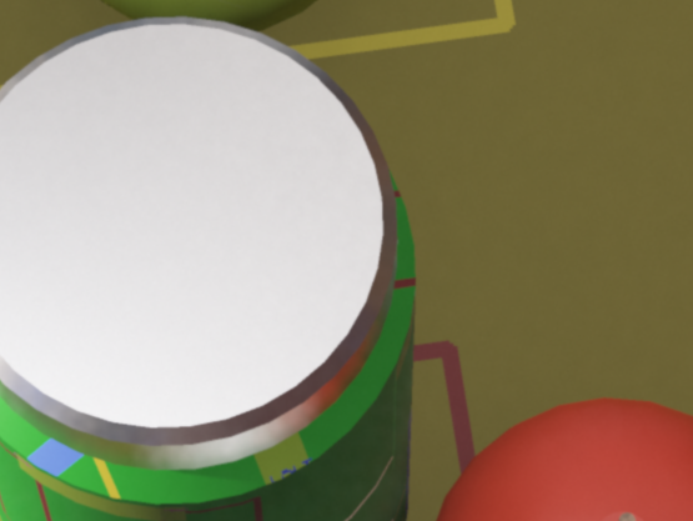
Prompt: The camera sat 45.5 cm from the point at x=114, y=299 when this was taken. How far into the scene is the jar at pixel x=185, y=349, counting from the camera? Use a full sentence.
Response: The distance from the camera to the jar at pixel x=185, y=349 is 45.3 cm.

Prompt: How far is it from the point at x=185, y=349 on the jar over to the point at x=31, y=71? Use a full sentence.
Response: Measured in 3D, the distance from the point at x=185, y=349 on the jar to the point at x=31, y=71 is 4.1 cm.

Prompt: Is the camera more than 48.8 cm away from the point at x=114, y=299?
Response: No.

